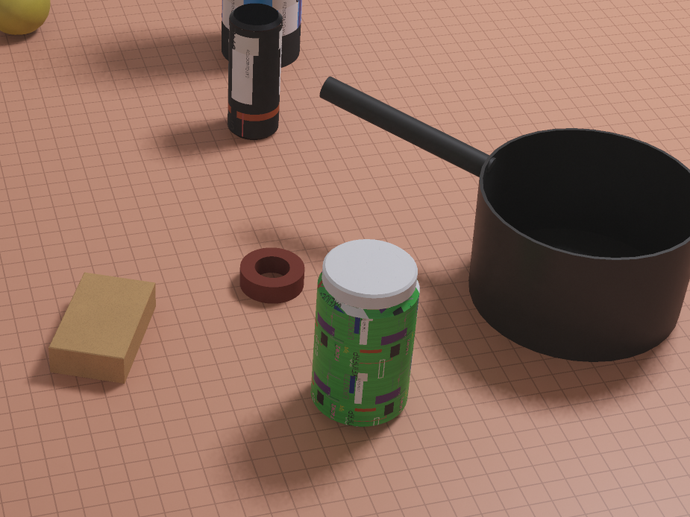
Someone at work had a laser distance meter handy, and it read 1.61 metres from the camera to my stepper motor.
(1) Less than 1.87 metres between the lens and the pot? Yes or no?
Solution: Yes.
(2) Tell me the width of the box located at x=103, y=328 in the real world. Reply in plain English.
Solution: The width across the box located at x=103, y=328 works out to 0.07 metres.
